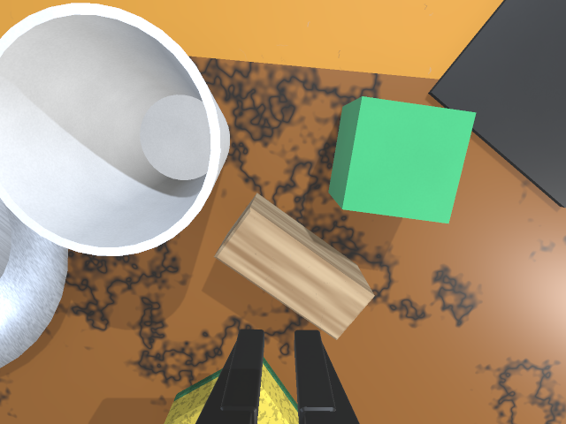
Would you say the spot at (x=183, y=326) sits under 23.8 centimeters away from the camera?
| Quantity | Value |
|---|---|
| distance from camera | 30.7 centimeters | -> No
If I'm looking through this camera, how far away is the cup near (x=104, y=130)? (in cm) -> The camera is 22.4 centimeters from the cup near (x=104, y=130).
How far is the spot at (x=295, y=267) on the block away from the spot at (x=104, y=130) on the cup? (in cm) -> 15.4 centimeters
